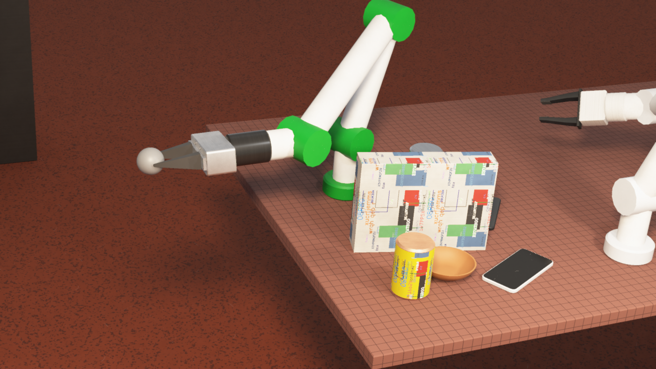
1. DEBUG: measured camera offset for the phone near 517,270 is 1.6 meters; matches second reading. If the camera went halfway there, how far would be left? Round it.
0.8 meters.
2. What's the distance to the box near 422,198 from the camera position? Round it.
1.6 meters.
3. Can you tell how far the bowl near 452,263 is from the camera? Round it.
1.6 meters.
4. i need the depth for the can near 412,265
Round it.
1.5 meters.
